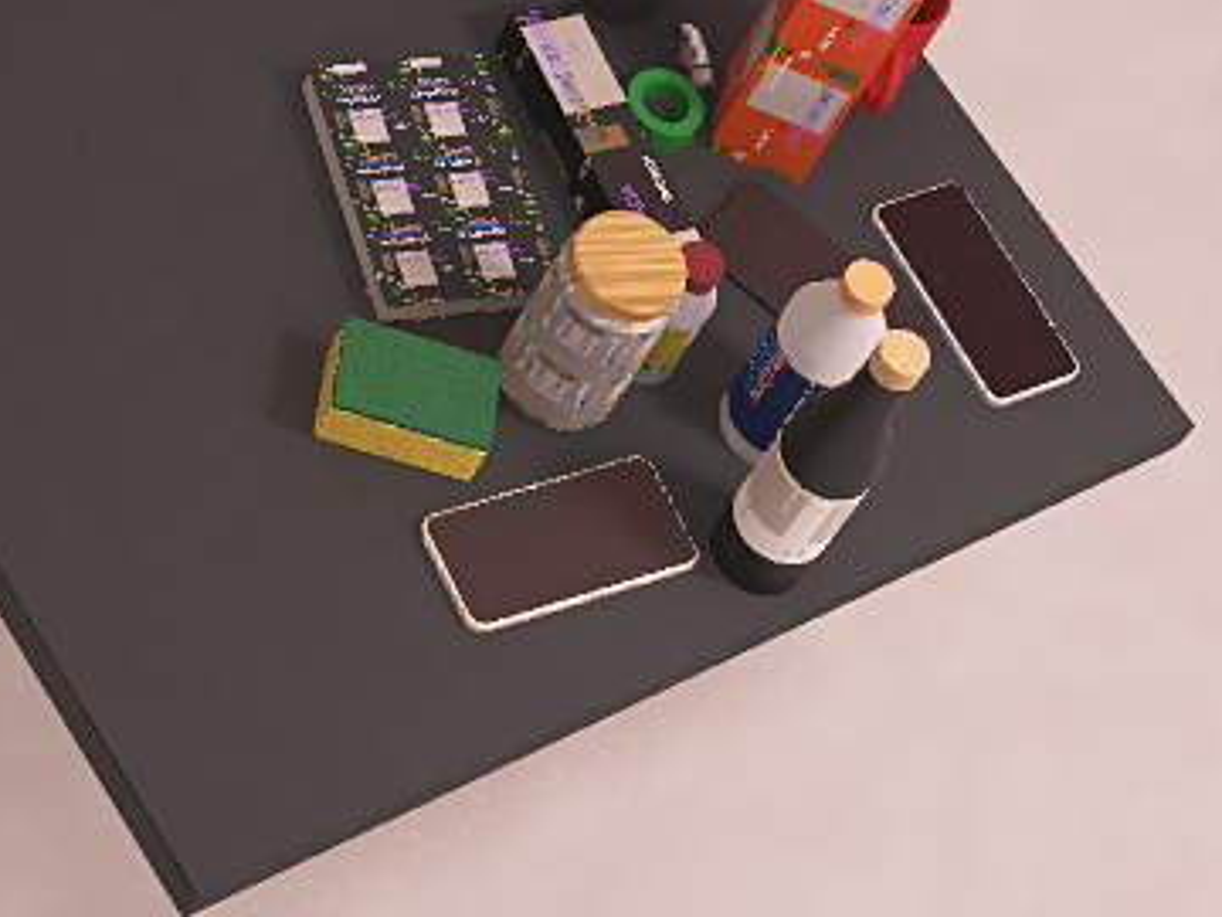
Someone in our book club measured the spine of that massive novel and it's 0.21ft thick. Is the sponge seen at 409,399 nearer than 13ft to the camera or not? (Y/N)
Y.
